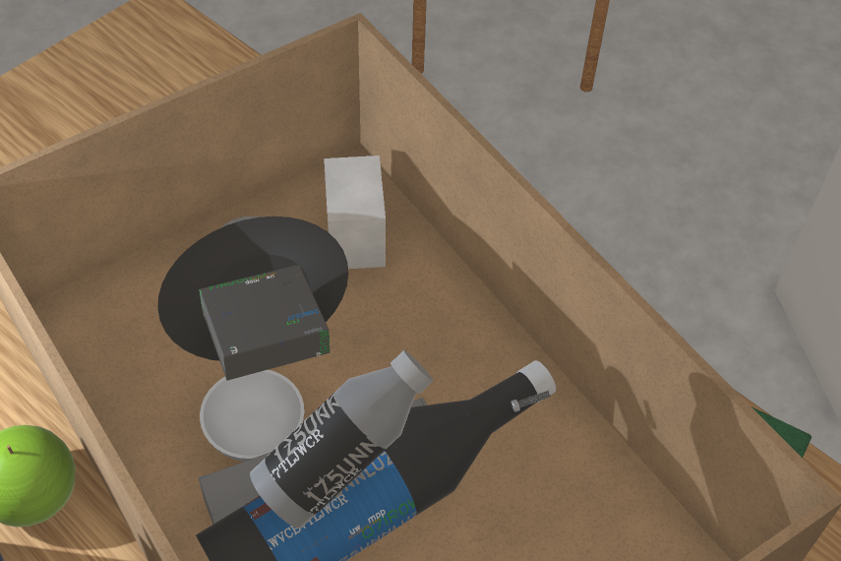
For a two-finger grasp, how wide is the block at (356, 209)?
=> About 5.1 cm
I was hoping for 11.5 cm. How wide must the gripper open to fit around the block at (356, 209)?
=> About 5.1 cm
